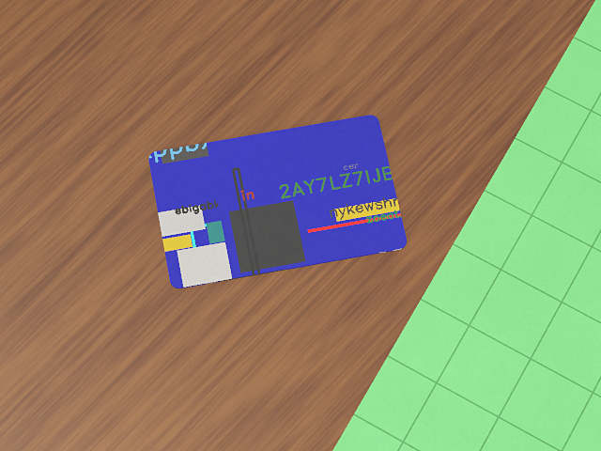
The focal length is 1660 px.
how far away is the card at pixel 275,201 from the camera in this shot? 23.7 inches.
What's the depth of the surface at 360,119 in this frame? 24.2 inches.
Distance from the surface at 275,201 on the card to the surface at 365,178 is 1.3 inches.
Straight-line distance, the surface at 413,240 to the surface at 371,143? 1.5 inches.
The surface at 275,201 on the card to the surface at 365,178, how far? 1.3 inches.
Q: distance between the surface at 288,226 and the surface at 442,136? 2.6 inches.
